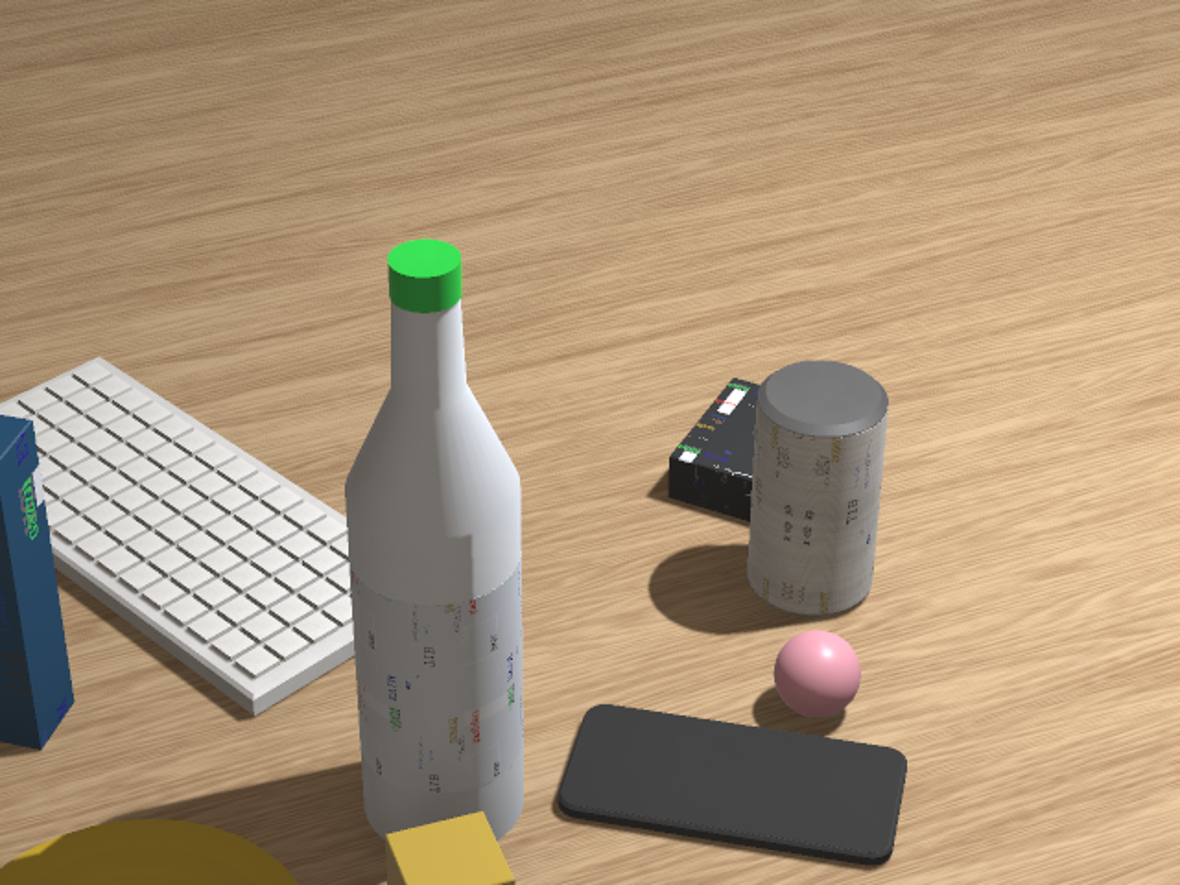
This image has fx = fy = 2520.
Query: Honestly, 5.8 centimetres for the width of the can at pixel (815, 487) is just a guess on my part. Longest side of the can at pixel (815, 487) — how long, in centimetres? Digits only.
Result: 13.3
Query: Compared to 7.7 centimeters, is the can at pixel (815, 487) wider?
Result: no
